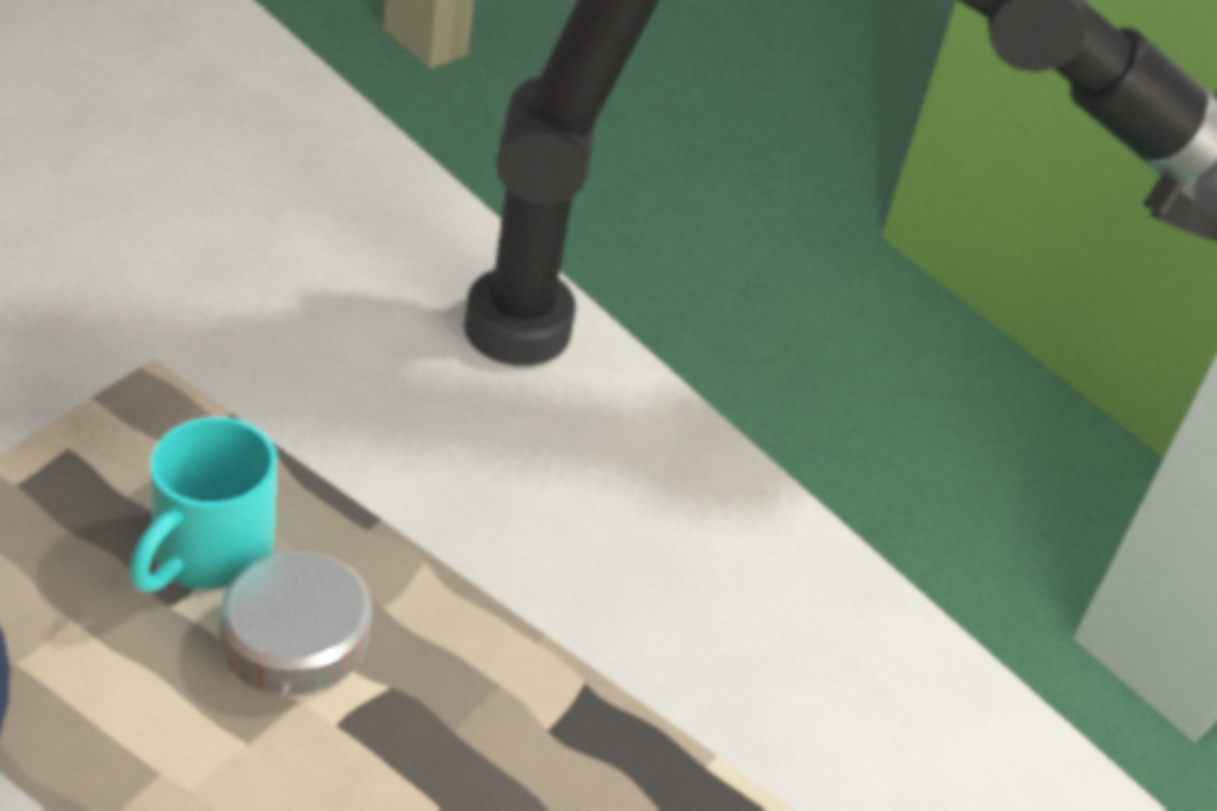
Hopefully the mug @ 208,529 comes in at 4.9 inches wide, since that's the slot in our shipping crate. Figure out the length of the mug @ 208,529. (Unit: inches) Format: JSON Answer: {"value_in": 3.9}
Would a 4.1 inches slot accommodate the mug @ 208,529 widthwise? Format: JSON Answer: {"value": true}
